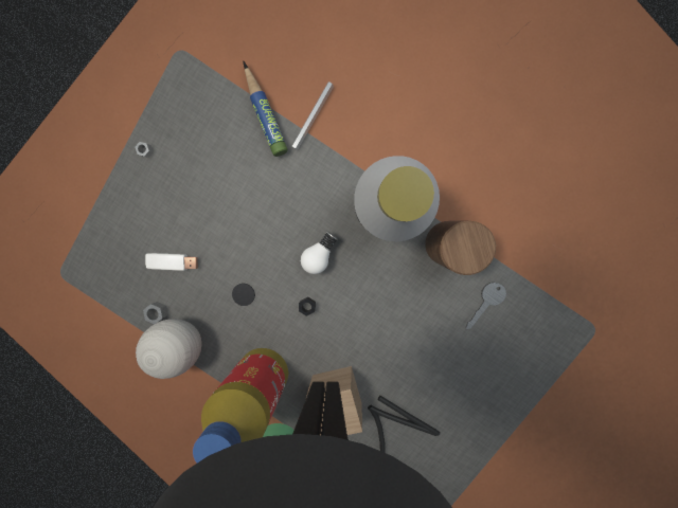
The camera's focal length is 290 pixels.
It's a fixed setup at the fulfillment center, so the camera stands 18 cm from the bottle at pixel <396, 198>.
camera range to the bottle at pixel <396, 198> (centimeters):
18
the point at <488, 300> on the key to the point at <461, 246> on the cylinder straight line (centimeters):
10.3
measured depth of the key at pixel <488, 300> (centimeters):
32.7
